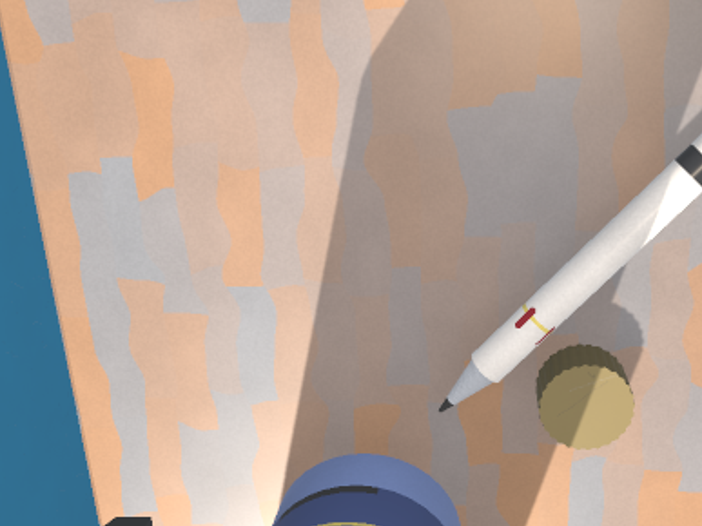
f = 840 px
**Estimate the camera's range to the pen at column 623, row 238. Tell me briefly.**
Somewhere near 0.186 m.

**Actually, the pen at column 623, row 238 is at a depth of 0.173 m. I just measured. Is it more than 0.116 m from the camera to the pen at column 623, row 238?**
yes

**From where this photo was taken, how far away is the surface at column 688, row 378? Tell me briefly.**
It's 0.19 m away.

